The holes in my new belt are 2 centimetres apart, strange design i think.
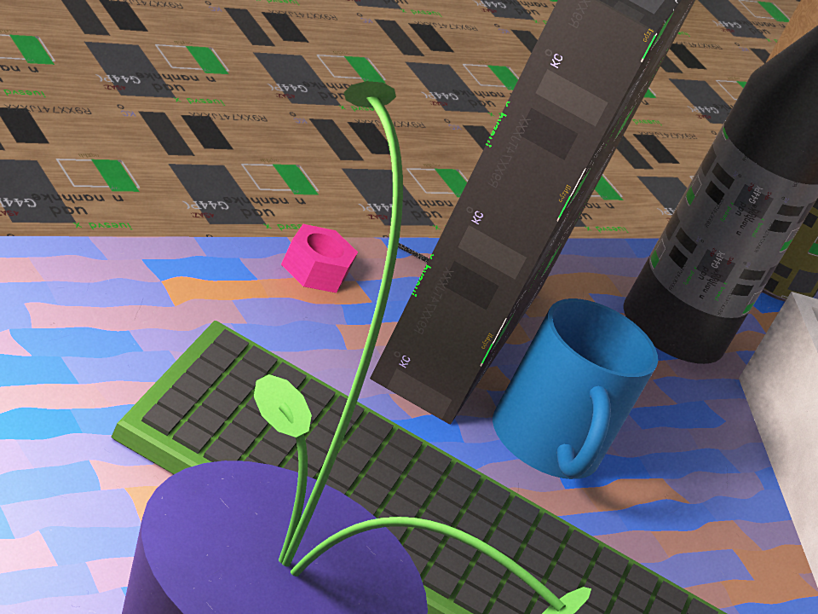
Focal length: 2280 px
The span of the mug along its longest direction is 11 centimetres.
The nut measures 4 centimetres across.
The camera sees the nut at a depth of 139 centimetres.
